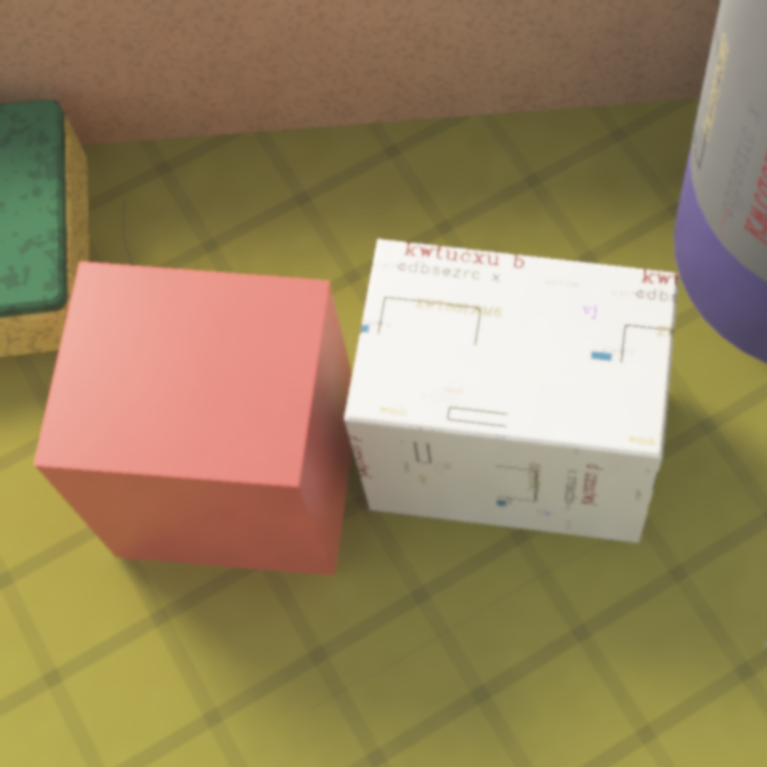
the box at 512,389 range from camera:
30.8 cm
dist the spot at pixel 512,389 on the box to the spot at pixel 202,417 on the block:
6.4 cm
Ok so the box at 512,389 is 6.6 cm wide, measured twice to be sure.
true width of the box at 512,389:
6.6 cm
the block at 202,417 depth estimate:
30 cm
